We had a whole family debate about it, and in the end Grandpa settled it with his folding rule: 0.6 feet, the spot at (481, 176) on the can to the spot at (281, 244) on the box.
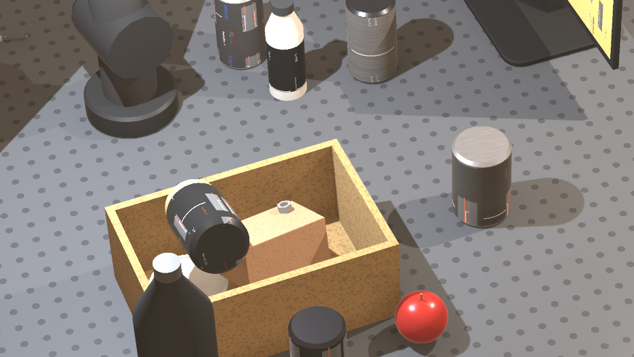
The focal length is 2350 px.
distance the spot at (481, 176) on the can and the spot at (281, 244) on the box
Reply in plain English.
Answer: According to the information above, 0.6 feet.
